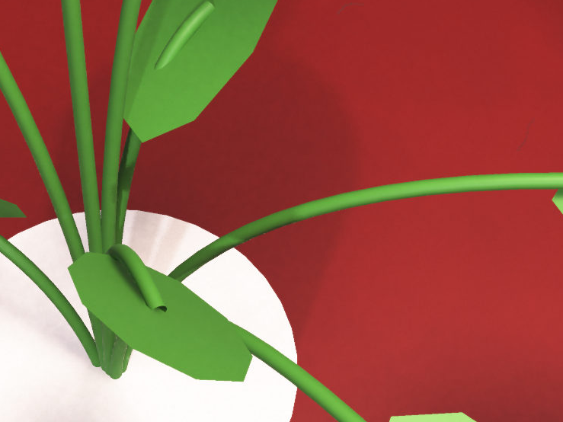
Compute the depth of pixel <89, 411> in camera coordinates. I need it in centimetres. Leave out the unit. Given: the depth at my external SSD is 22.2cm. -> 43.5
